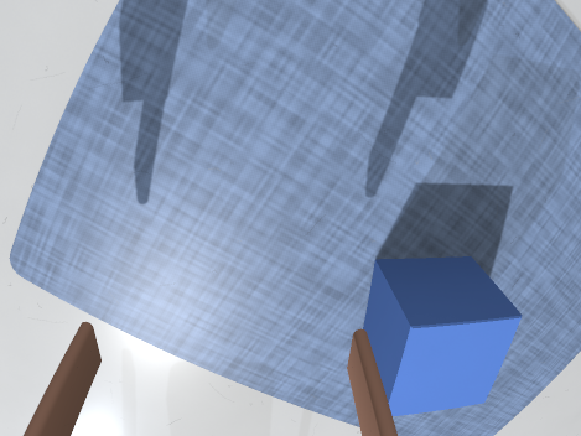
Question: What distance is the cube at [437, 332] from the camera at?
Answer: 13.1 cm.

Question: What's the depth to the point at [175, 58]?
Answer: 13 cm.

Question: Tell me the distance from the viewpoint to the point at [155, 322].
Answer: 17 cm.

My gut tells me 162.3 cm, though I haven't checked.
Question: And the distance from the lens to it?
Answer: 17 cm.

